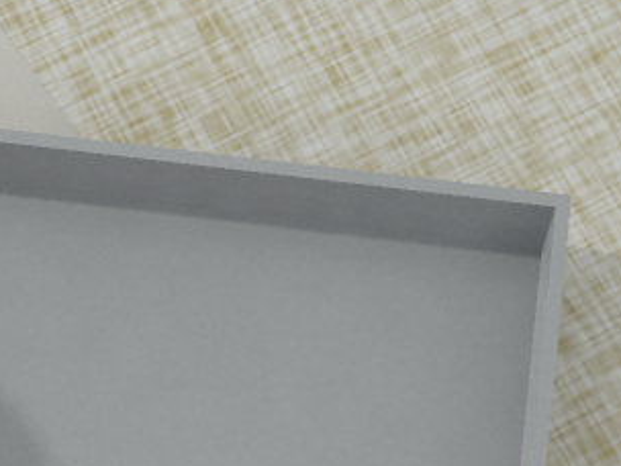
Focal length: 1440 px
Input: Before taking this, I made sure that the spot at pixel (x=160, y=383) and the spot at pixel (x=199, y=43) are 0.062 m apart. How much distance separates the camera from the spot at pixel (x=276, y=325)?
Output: It's 0.235 m away.
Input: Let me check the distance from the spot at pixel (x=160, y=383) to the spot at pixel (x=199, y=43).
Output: Using the given value, 0.062 m.
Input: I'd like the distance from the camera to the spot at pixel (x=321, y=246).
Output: That's 0.24 m.
